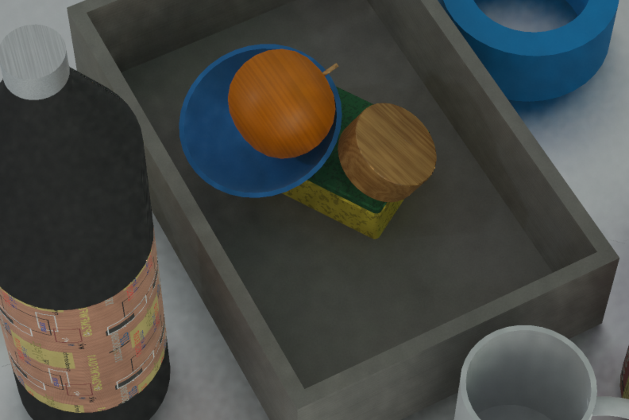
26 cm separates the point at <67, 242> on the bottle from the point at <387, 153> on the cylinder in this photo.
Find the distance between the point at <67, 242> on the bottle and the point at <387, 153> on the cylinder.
26 cm
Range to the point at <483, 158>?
117.8 cm
